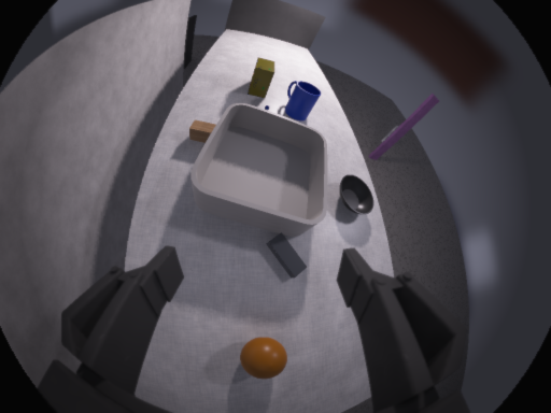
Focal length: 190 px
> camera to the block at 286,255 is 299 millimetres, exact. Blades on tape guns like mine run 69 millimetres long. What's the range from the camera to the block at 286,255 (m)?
The camera is 0.299m from the block at 286,255.
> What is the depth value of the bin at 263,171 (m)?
That's 0.372m.
